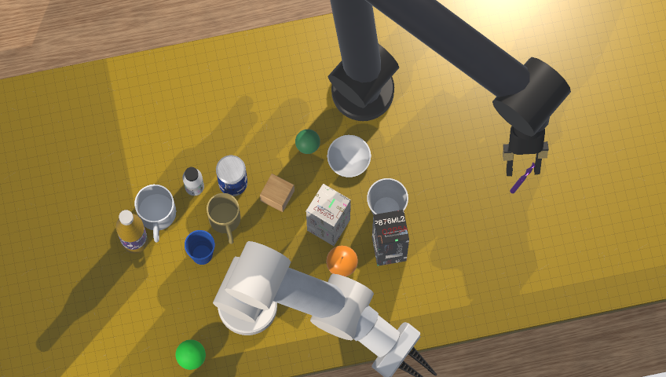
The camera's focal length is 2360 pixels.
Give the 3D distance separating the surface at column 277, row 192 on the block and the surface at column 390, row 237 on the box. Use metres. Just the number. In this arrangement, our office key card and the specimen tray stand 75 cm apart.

0.33

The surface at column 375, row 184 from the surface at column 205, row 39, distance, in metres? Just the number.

0.55

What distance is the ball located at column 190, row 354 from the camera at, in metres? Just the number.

5.2

